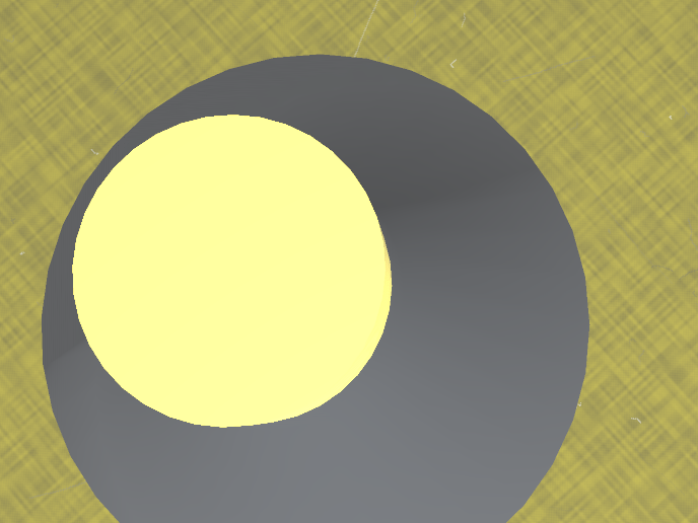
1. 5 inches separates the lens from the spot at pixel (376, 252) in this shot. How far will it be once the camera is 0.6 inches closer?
That would be 4.4 inches.
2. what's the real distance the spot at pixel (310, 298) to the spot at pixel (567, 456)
I get 13.8 inches.
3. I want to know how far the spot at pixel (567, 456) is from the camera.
That's 18.1 inches.
